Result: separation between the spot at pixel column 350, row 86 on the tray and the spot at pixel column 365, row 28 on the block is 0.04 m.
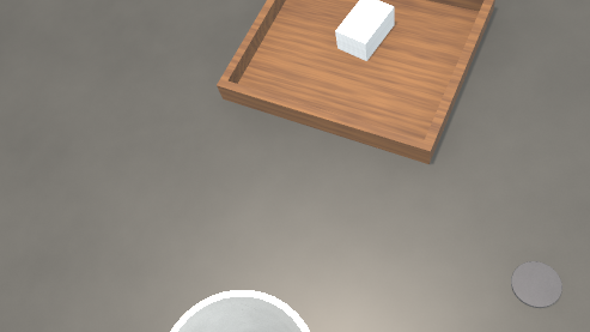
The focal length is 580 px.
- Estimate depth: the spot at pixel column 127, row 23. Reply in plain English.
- The camera depth at the spot at pixel column 127, row 23 is 0.46 m.
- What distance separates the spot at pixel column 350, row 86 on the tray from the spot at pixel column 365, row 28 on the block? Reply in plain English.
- The direct distance between the spot at pixel column 350, row 86 on the tray and the spot at pixel column 365, row 28 on the block works out to 0.04 m.
